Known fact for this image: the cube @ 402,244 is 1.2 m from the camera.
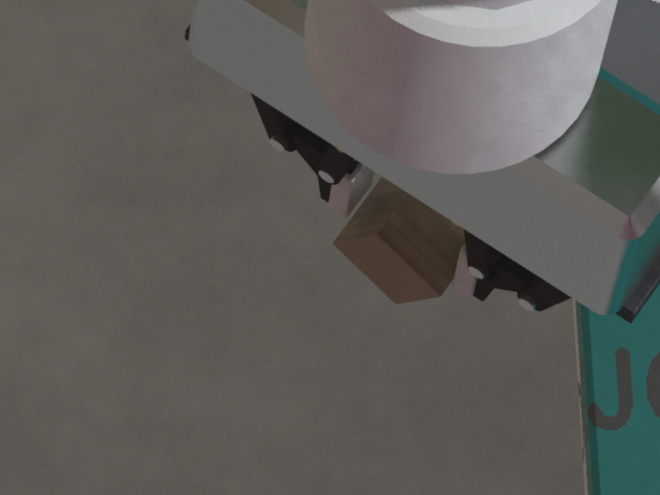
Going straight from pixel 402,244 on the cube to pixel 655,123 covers 0.1 m.
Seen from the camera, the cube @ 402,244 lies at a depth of 1.2 m.
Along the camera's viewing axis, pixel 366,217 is 1.2 m out.
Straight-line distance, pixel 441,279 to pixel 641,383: 0.1 m.
